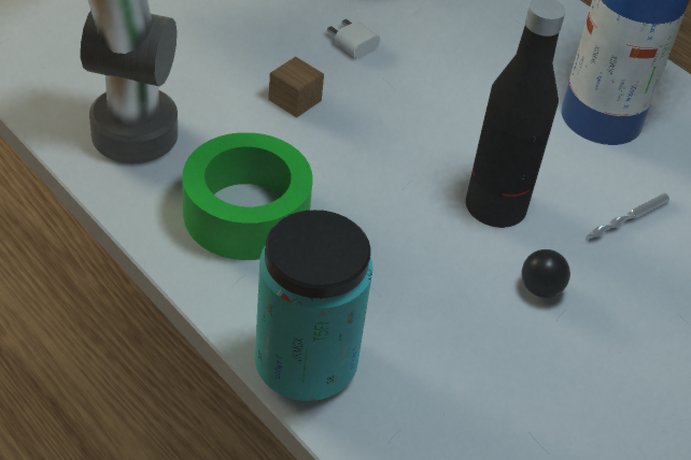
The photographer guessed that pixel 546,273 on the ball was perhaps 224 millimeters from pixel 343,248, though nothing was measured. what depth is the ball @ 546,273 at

About 969 millimeters from the camera.

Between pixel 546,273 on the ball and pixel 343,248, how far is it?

About 226 millimeters.

